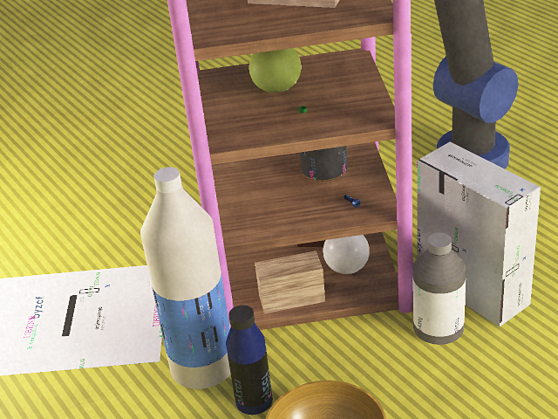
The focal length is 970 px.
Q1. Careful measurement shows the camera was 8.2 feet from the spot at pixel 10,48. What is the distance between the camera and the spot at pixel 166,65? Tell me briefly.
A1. The depth is 7.7 feet.

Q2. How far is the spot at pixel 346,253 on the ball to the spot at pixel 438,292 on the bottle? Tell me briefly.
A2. 0.6 feet

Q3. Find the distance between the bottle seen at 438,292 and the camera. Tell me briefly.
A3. The camera is 4.8 feet from the bottle seen at 438,292.

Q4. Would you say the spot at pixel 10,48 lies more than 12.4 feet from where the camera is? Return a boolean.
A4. false

